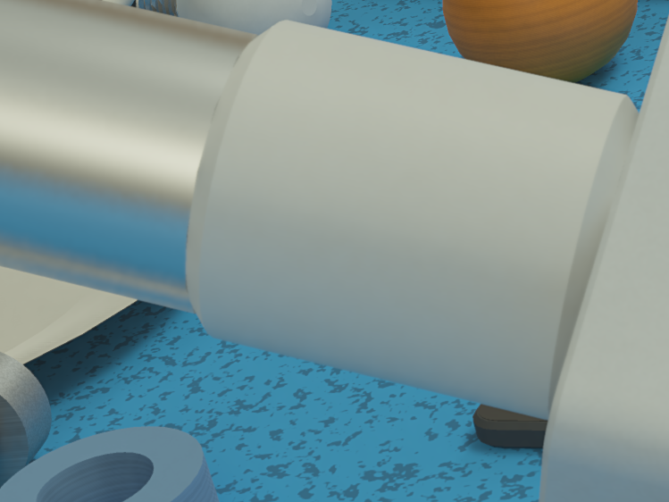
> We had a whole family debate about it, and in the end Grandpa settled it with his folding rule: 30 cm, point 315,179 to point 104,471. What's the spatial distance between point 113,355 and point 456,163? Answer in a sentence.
The distance from point 113,355 to point 456,163 is 39.1 cm.
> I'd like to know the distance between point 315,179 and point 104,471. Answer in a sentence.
The distance from point 315,179 to point 104,471 is 30 cm.
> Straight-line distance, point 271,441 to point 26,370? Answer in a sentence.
Between point 271,441 and point 26,370, the distance is 6.5 cm.
